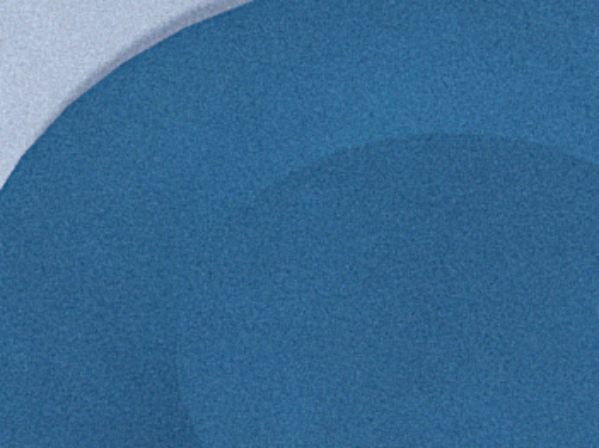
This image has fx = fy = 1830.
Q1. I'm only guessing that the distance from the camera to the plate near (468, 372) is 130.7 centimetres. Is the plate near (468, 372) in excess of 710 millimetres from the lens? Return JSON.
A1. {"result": false}

